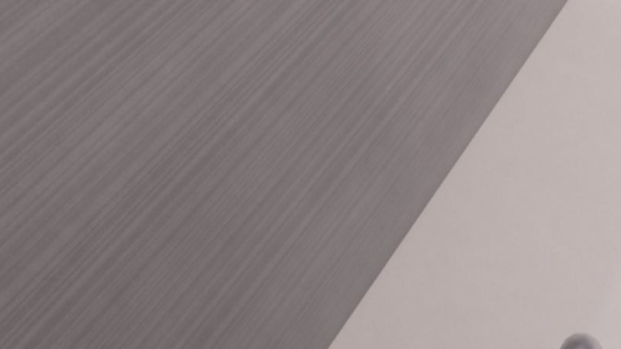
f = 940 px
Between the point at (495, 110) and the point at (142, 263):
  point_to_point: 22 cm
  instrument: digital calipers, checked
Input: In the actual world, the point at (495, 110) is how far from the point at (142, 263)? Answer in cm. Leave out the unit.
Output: 22
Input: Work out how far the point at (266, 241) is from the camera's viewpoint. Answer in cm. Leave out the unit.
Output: 23.8
